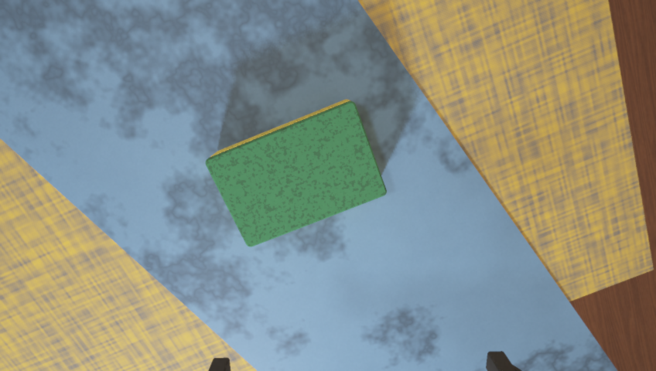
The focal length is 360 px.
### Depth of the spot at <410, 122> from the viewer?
9.5 inches

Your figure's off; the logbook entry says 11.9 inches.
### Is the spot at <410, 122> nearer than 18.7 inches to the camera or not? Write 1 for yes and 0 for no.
1

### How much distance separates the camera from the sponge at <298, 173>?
10.8 inches

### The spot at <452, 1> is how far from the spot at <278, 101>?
6.1 inches

